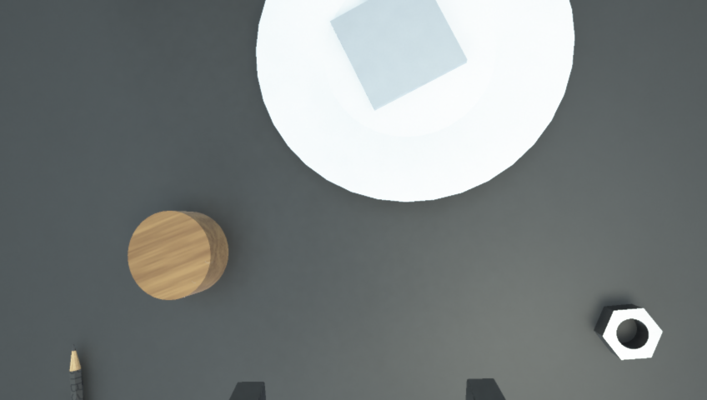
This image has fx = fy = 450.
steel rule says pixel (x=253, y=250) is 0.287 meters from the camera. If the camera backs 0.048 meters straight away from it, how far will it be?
0.335 meters.
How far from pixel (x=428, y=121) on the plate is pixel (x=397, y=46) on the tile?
About 0.048 meters.
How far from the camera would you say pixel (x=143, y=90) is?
About 0.303 meters.
